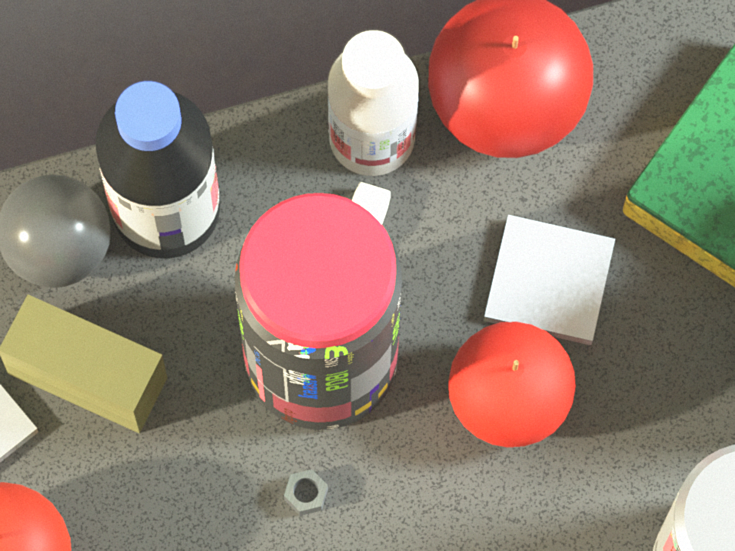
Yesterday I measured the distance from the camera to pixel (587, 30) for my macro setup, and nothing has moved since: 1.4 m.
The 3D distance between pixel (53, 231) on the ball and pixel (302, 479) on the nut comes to 0.17 m.
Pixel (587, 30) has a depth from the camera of 1.4 m.
